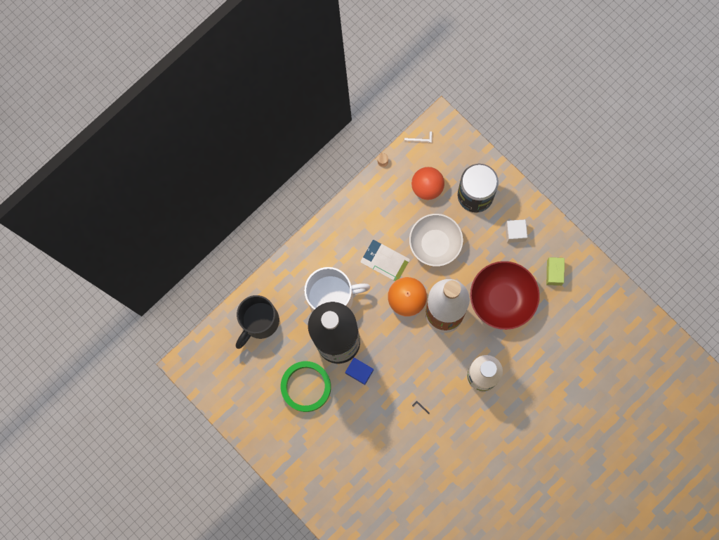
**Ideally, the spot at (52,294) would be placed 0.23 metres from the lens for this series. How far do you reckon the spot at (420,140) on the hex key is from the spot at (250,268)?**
It comes to 1.01 metres.

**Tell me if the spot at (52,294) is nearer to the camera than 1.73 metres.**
nope

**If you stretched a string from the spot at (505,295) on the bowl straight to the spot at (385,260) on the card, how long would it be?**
About 0.25 metres apart.

